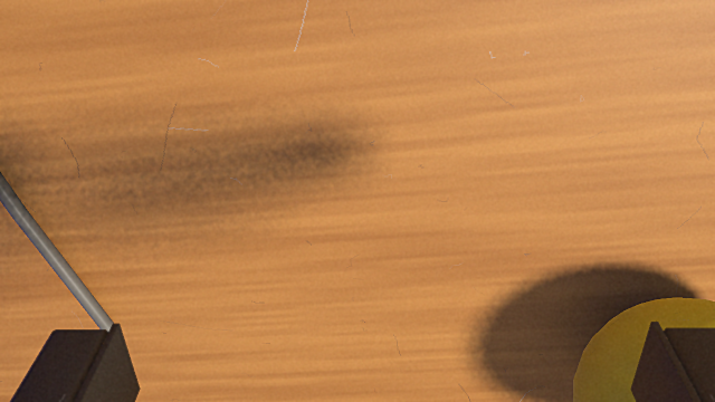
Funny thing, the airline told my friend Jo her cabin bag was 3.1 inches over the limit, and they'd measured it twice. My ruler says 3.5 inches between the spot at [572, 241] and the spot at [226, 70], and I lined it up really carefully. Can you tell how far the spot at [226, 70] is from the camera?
5.2 inches
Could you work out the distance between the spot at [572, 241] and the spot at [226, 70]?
3.5 inches
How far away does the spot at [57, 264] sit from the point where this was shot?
6.2 inches
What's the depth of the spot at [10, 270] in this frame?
6.4 inches
